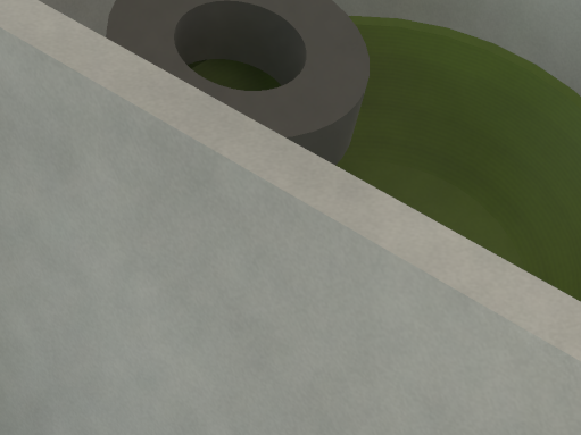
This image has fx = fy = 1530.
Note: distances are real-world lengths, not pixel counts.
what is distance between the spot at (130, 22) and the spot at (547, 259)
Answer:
12 cm.
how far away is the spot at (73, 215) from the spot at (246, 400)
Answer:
4.5 cm.
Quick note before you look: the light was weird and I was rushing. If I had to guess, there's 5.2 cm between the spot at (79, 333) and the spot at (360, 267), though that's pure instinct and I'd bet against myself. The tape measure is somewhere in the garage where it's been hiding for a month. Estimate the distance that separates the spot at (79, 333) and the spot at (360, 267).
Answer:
8.5 cm.
